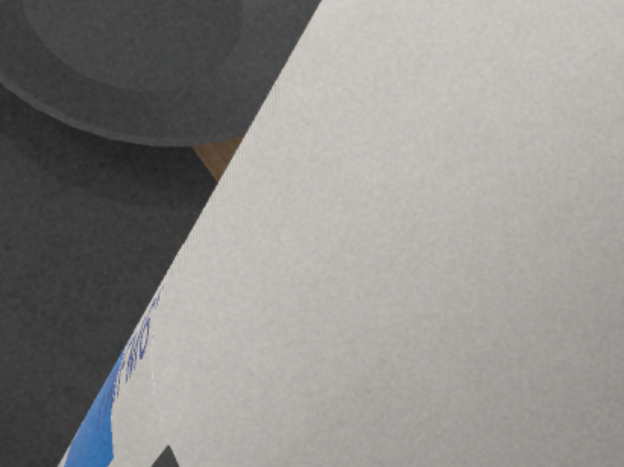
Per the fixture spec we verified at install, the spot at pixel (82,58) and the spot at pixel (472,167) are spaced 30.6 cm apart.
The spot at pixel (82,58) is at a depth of 42.4 cm.
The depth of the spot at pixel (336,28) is 16 cm.
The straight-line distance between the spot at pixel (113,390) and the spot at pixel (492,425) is 12.7 cm.
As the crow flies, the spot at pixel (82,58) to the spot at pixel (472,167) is 30.6 cm.
